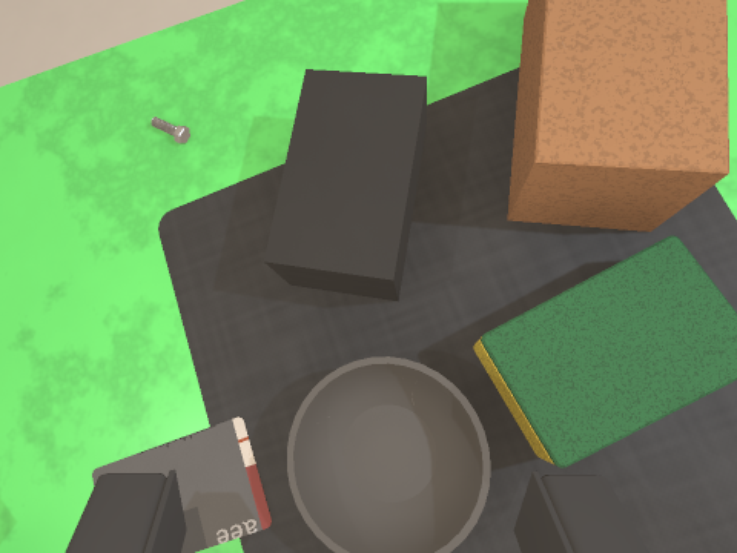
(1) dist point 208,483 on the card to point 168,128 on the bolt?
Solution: Just about 0.198 meters.
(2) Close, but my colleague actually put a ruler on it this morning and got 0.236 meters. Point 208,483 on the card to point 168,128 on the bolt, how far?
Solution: 0.236 meters, going by the figure you gave.
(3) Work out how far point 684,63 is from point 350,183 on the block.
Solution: It comes to 0.161 meters.
